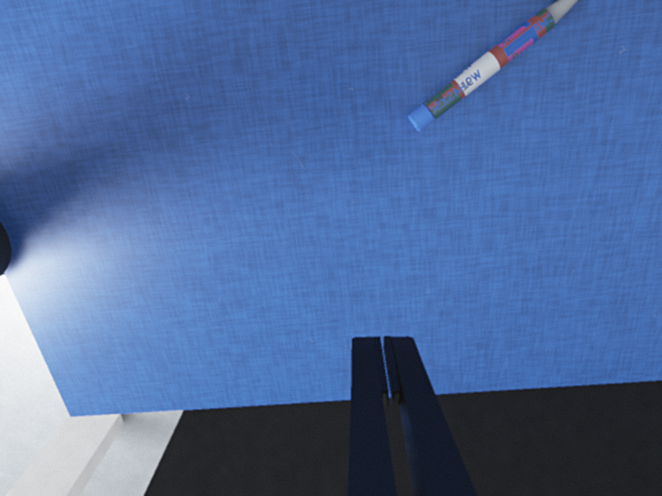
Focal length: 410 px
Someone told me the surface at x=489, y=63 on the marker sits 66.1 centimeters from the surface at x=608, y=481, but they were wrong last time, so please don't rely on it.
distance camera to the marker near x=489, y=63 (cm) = 27.1
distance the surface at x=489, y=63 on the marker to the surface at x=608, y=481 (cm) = 54.8
